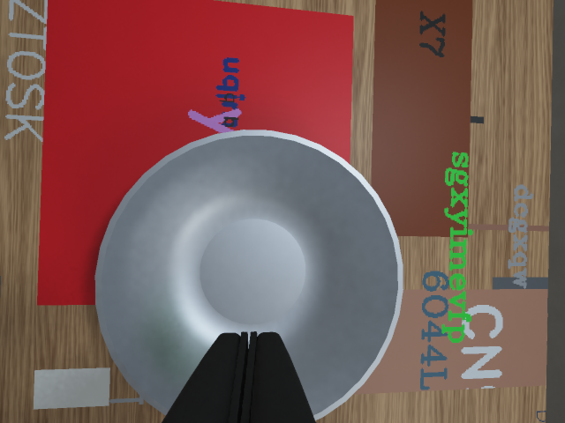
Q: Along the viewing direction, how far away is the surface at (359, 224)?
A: I'd say 21.1 cm.
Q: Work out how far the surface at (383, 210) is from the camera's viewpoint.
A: Its depth is about 19.6 cm.
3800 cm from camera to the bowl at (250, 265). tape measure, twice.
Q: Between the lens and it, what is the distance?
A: About 22.2 cm, going by the photo. Is 3800 cm a typo?
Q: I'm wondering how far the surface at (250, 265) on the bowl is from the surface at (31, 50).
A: roughly 17.8 cm
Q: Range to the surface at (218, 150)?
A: About 19.1 cm from the camera.
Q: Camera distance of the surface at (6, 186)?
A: The camera is 20.6 cm from the surface at (6, 186).
